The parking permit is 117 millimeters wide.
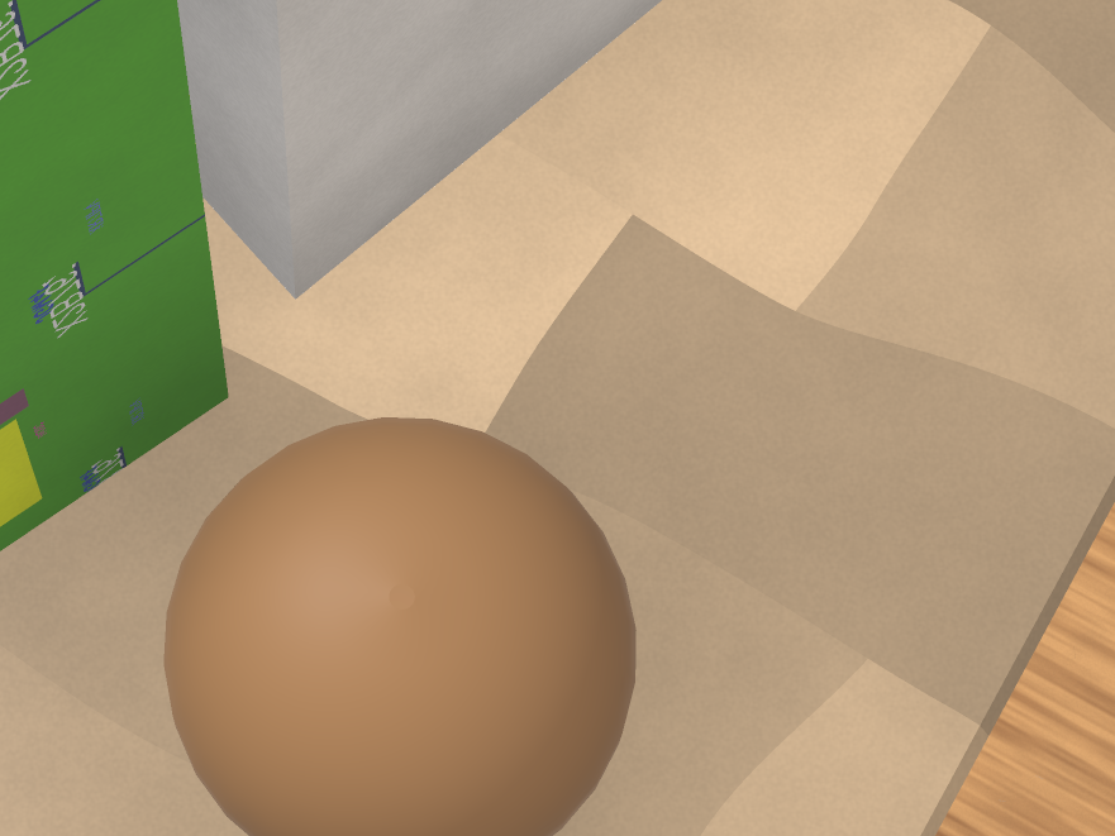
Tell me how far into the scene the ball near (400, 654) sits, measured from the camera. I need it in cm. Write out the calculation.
True span ≈ 6.5 cm
Endpoints: (221, 502), (578, 807)
Span in the image = sqrt((578 - 221)^2 + (807 - 502)^2) = 470 px
Focal length ≈ 3640 px
Distance = focal length * true span / span in the image = 3640 * 6.5 / 470 = 50.3 cm
